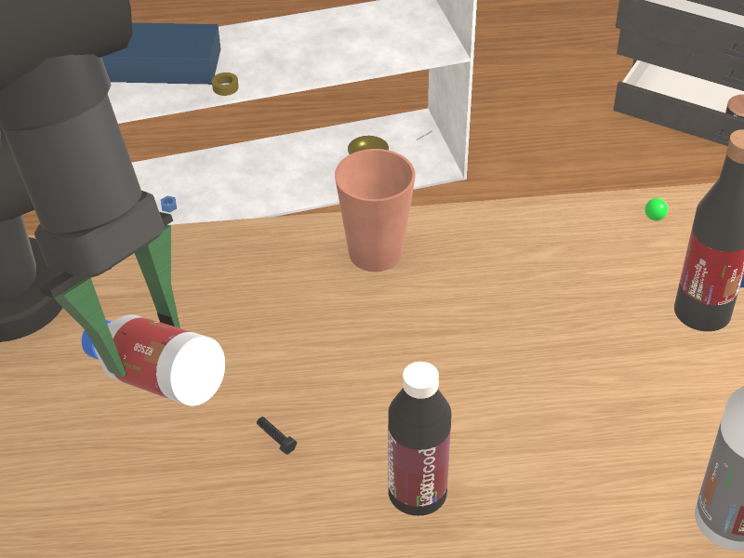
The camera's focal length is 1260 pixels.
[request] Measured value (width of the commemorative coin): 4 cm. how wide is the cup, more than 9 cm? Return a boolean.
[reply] False
